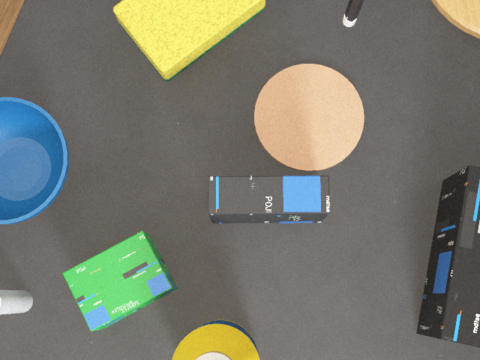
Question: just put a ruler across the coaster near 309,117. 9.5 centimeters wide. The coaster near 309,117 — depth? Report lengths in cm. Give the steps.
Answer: Actual span ≈ 9.5 cm (as stated)
Edge pixels: (254, 117), (363, 117)
Span in pixels = 363 - 254 = 109 px
Focal length ≈ 710 px
Depth = focal length * actual span / span in pixels = 710 * 9.5 / 109 = 61.9 cm
